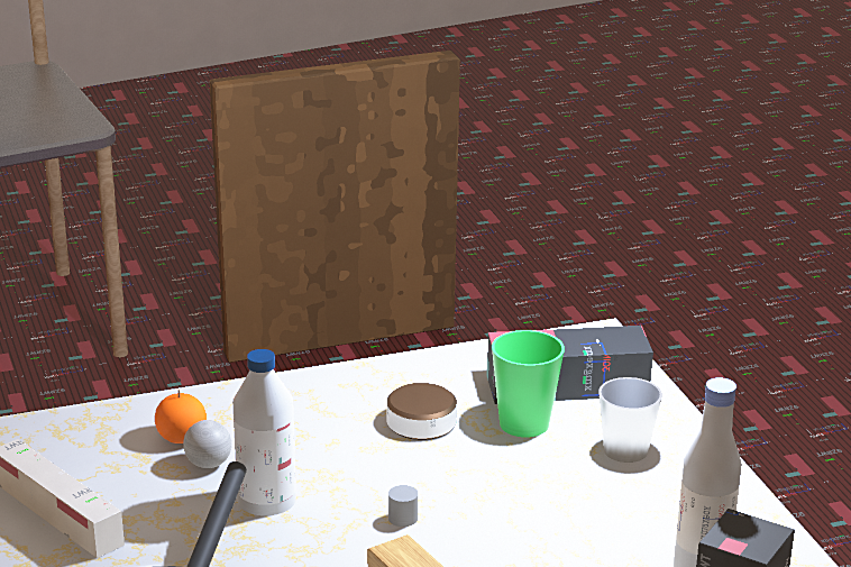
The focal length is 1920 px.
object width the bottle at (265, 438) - 0.06 m
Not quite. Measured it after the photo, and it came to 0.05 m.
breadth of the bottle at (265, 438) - 0.05 m
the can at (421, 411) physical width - 0.06 m
